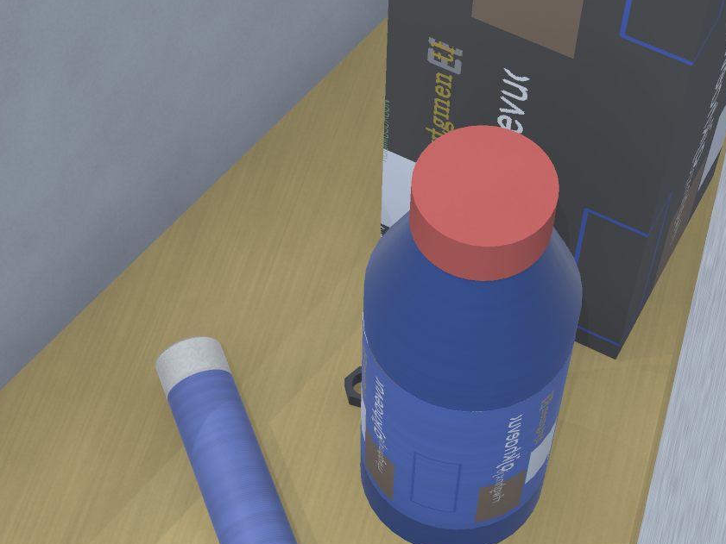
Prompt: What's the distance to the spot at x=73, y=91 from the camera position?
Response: It's about 44.3 cm away.

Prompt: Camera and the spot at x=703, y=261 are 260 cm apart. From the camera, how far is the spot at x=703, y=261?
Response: From what you told me, 260 cm.

